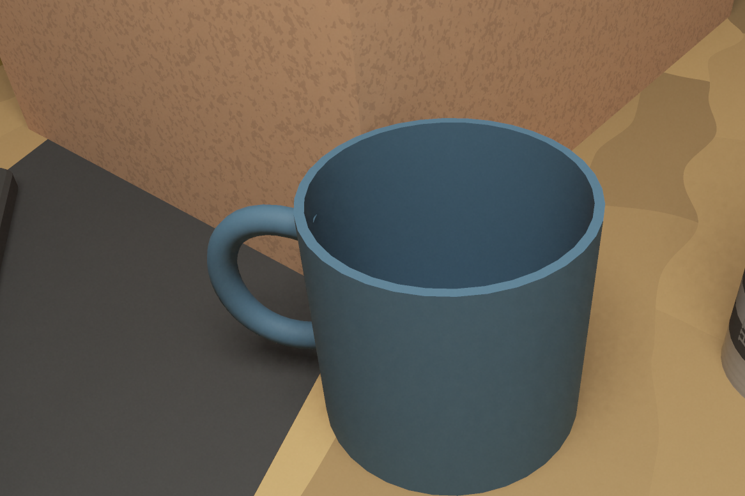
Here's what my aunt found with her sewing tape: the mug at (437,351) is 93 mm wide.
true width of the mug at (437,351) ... 93 mm
